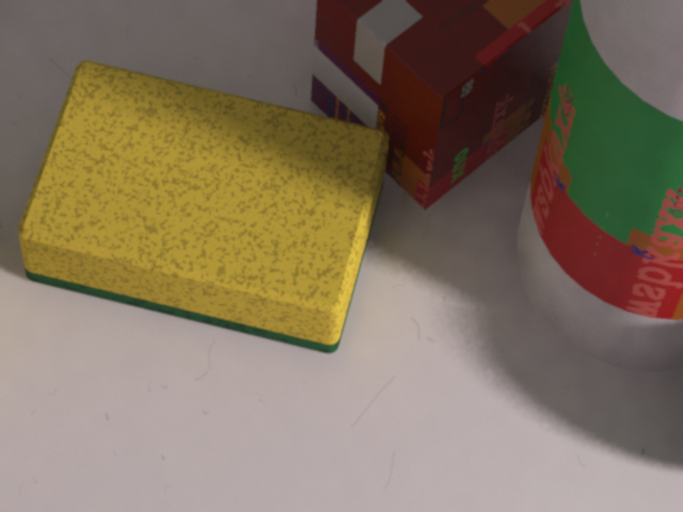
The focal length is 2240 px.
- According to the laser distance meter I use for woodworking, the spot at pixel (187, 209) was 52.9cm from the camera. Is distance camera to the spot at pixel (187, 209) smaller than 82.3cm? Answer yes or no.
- yes
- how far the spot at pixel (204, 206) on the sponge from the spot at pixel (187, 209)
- I get 0.4cm.
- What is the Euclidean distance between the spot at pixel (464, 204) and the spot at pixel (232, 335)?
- It comes to 6.8cm.
